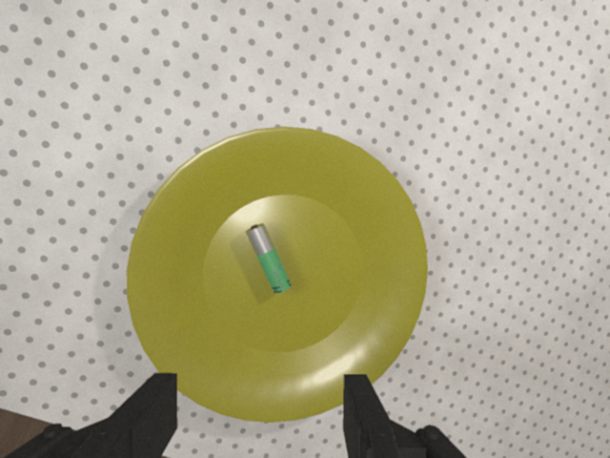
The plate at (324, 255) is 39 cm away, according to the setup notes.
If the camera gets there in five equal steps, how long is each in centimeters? 7.8
